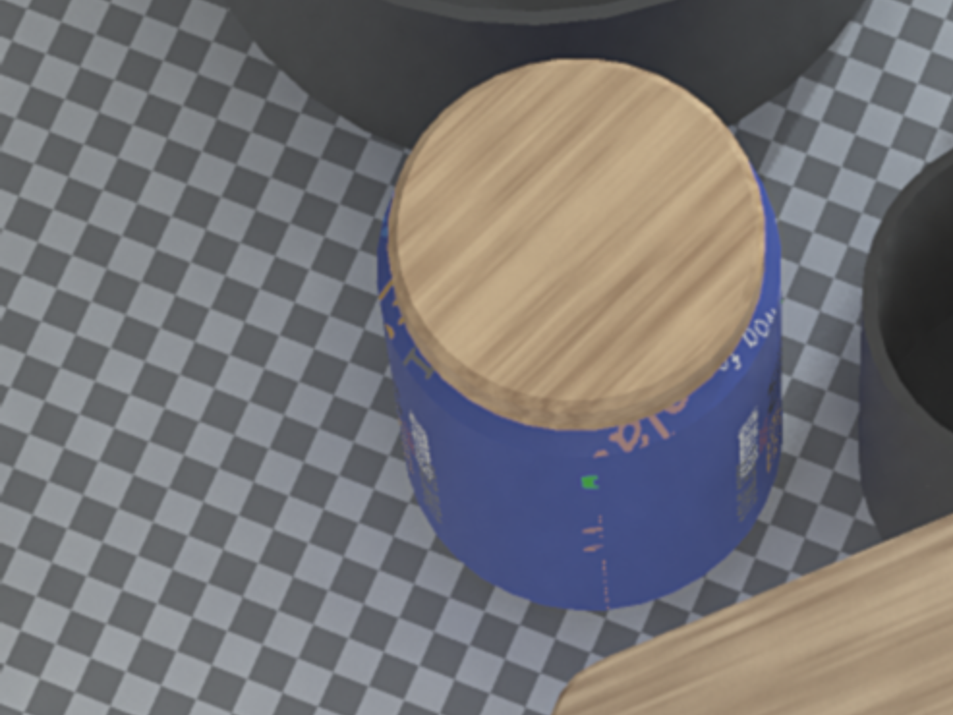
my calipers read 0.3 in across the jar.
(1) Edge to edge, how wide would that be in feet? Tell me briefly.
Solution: That 0.3 in doesn't fit this picture. I'd estimate 0.3 feet.
